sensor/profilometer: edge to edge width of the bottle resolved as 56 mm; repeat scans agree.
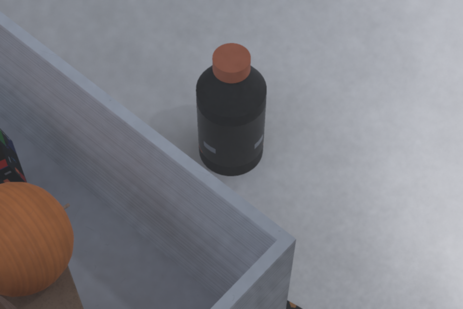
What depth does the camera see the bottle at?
659 mm
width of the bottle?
56 mm
